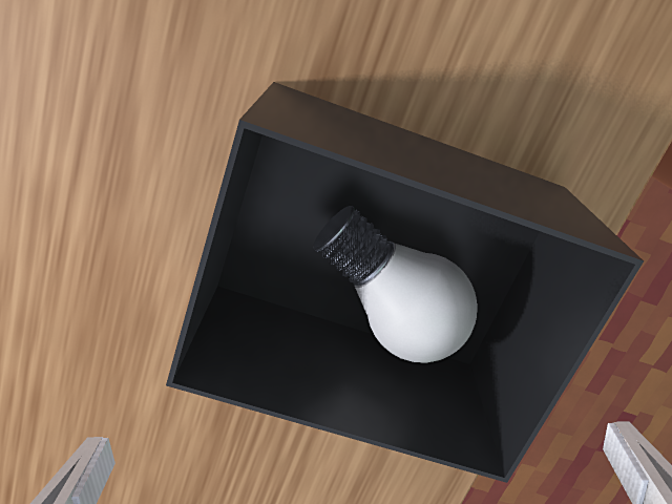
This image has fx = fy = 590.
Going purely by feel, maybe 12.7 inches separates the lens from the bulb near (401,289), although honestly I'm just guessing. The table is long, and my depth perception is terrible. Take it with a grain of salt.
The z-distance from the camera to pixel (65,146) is 10.7 inches.
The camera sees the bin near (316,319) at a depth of 11.7 inches.
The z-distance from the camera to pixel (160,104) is 10.3 inches.
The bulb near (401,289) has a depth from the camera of 9.7 inches.
